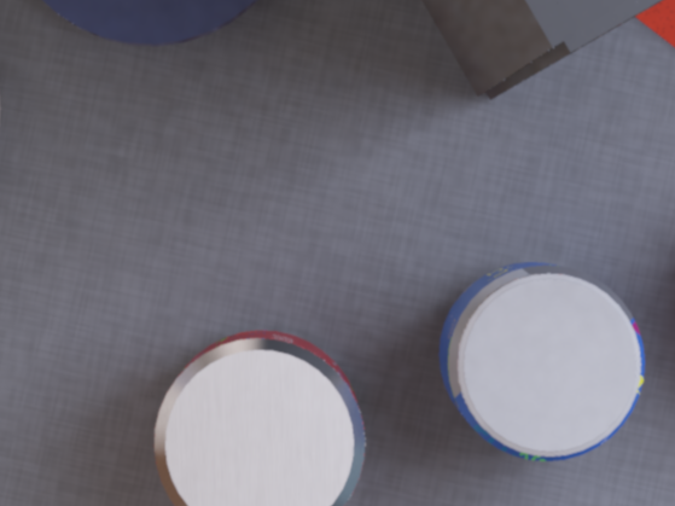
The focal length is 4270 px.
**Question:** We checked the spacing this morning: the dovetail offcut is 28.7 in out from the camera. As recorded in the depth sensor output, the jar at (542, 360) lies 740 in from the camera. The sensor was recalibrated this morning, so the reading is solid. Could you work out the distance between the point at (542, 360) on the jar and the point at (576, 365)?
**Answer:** About 0.5 in apart.

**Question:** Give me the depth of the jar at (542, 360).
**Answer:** 740 in can't be right. It looks like about 58.2 in.

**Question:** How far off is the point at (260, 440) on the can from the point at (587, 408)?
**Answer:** Estimated: 4.5 in.

